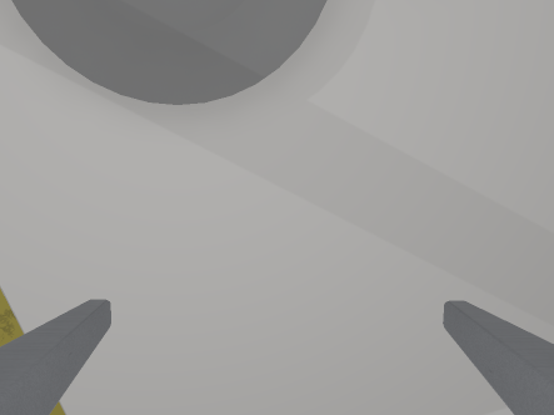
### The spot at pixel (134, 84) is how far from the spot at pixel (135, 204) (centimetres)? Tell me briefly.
The spot at pixel (135, 204) and the spot at pixel (134, 84) are 8.3 cm apart.

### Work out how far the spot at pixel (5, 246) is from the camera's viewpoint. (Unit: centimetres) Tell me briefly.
The spot at pixel (5, 246) is at a depth of 31.3 cm.

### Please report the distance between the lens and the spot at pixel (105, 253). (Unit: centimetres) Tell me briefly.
The z-distance from the camera to the spot at pixel (105, 253) is 32.5 cm.

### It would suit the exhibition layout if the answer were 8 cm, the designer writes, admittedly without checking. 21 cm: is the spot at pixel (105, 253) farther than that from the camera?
Yes

